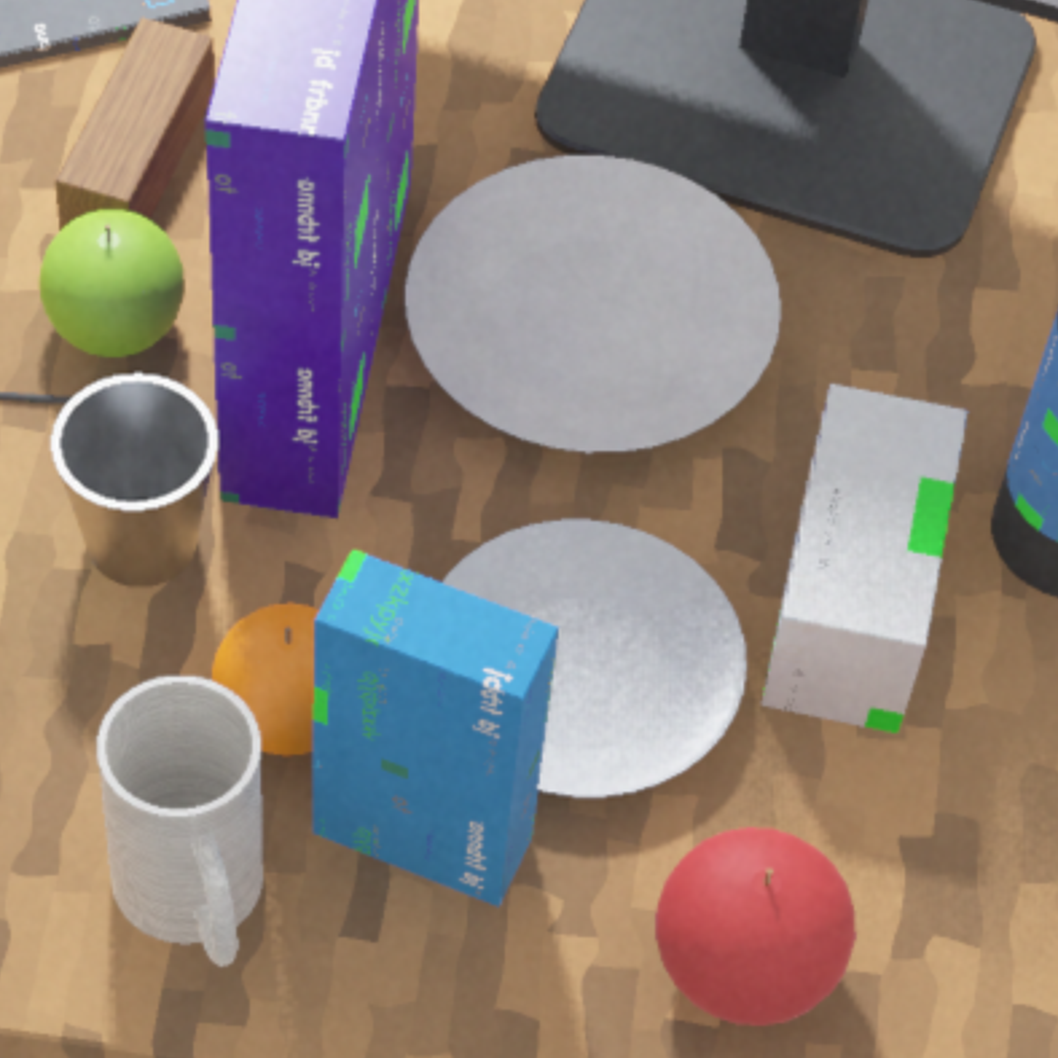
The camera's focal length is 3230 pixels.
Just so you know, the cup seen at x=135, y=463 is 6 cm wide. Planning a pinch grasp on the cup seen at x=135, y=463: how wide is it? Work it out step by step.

True size = 6.0 cm, as given
No estimate is needed, so the answer is 6.0 cm.
